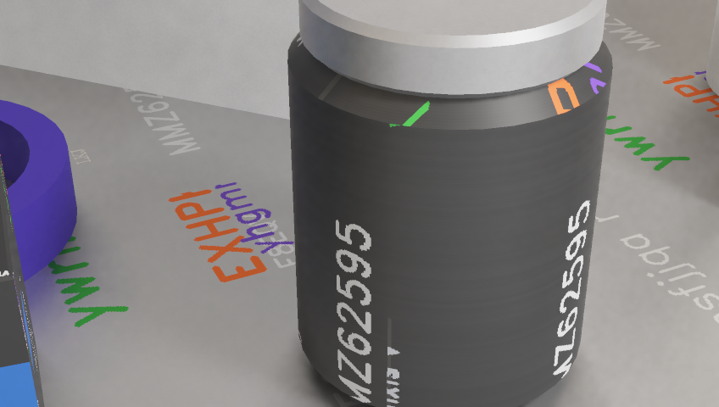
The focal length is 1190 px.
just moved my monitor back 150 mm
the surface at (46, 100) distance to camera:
471 mm
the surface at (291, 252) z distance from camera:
380 mm
